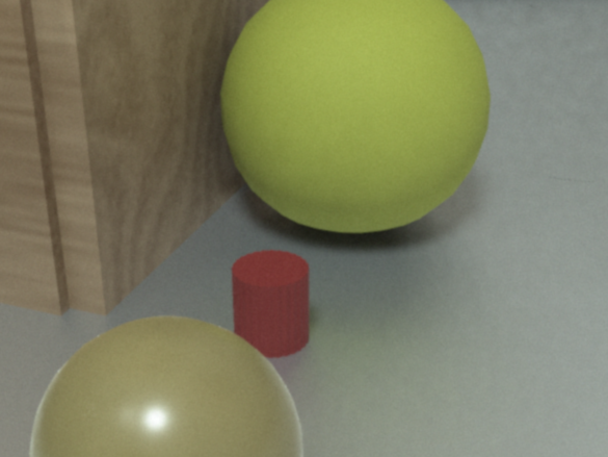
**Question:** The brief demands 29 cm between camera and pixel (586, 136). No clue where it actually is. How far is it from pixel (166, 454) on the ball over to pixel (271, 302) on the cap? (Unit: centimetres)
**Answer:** 7.5 centimeters

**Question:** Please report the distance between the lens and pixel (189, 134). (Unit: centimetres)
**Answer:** 25.7 centimeters

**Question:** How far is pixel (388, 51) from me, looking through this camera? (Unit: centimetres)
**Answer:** 23.3 centimeters

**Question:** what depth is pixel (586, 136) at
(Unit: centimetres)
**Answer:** 32.3 centimeters

